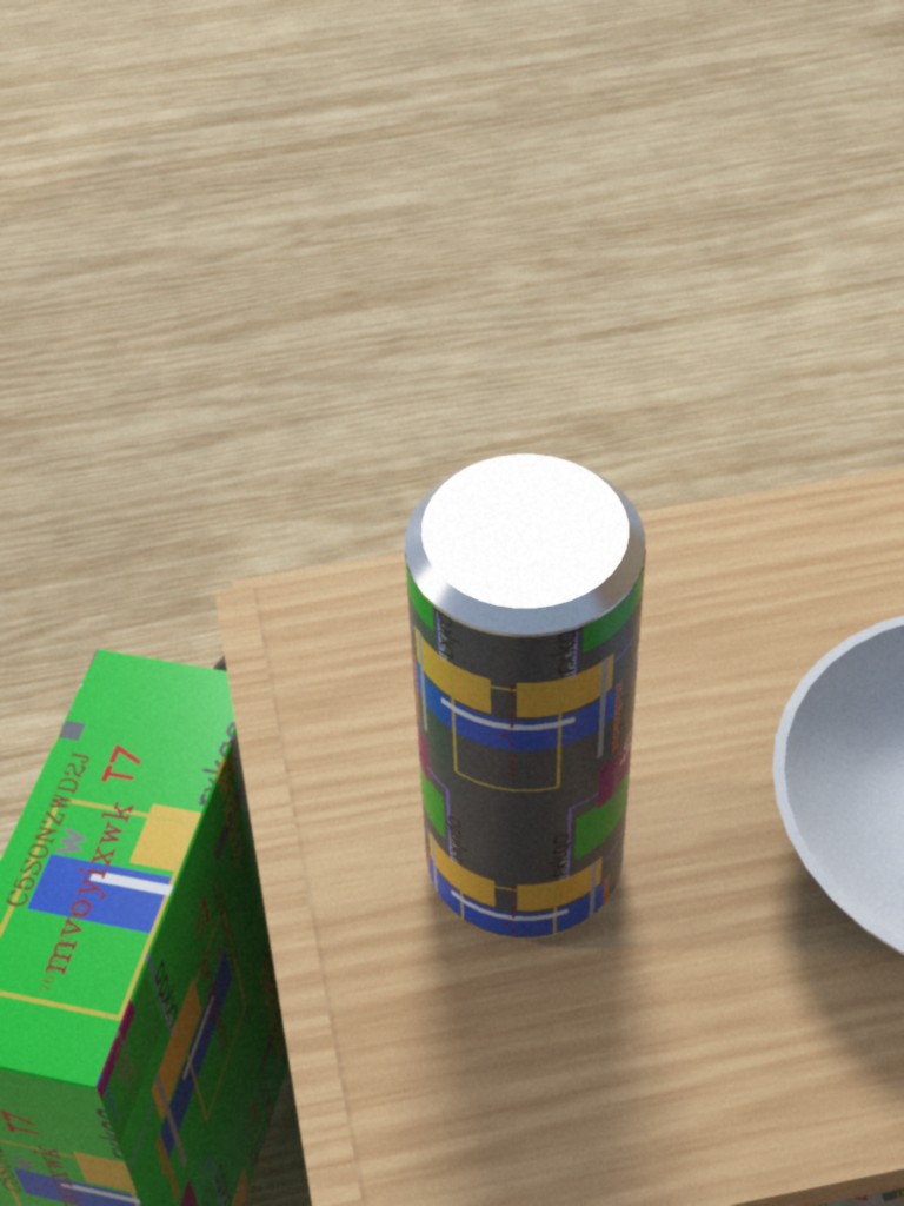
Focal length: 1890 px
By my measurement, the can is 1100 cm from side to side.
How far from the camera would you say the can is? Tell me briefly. The depth is 41.4 cm.
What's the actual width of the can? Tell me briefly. That 1100 cm doesn't fit this picture. I'd estimate 5.1 cm.
